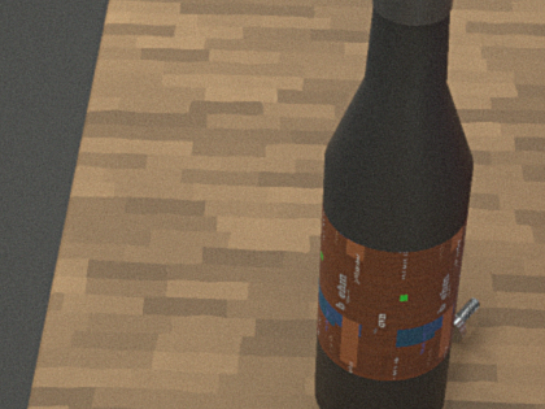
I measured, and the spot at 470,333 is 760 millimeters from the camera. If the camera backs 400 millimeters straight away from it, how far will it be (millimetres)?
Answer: 1160 millimeters
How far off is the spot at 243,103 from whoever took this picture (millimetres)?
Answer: 892 millimeters
